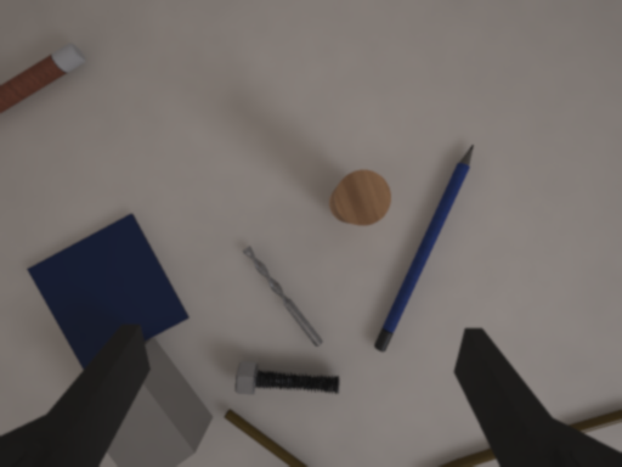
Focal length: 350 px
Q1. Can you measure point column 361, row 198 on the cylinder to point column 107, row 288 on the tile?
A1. approx. 0.181 m

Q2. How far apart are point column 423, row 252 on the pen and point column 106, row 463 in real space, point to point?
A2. approx. 0.26 m

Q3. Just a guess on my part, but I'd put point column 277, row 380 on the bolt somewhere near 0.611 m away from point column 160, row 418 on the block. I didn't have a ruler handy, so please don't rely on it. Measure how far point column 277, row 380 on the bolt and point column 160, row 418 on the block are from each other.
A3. approx. 0.07 m

